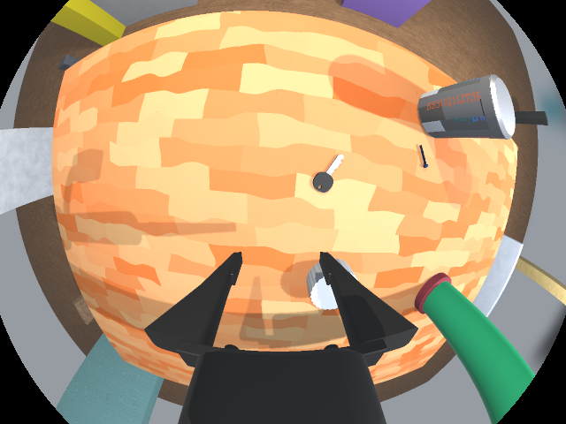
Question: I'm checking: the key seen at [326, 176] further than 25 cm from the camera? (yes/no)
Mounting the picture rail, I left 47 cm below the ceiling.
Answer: no

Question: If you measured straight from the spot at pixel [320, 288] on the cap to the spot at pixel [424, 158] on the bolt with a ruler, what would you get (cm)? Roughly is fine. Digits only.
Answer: 21

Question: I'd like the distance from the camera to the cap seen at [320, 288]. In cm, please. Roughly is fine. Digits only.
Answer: 20

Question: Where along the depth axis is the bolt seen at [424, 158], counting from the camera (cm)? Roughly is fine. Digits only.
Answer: 19

